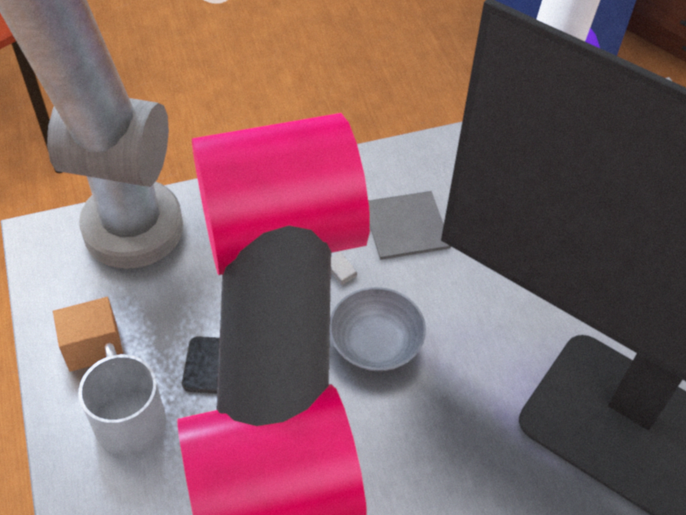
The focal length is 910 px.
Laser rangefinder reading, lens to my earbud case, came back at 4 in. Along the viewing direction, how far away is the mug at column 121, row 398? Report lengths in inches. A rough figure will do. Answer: 44
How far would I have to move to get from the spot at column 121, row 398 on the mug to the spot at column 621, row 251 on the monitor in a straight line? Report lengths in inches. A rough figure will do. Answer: 24
